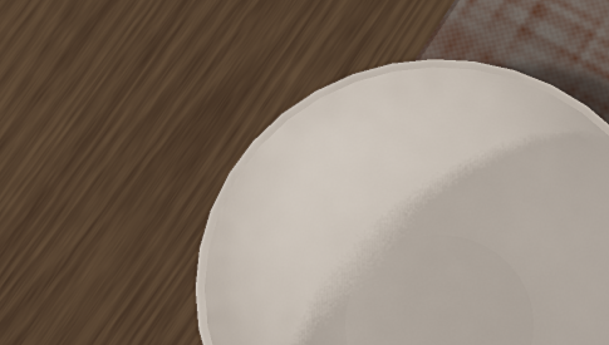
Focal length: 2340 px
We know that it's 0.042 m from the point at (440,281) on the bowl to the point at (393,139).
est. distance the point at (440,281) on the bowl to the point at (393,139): 0.042 m.
